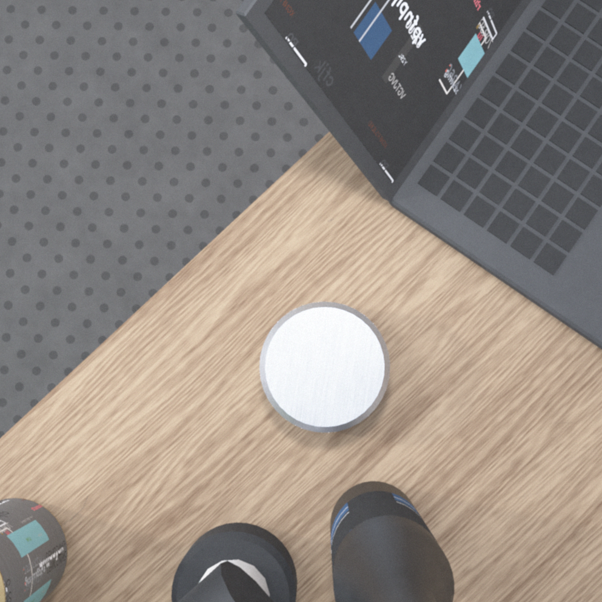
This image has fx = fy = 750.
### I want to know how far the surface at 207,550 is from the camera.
around 479 mm

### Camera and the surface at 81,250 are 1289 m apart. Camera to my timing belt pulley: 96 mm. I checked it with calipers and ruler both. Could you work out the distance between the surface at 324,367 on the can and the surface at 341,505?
around 90 mm

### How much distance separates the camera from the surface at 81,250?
I think there's been a mix-up: it looks like 1289 mm, not 1289 m.

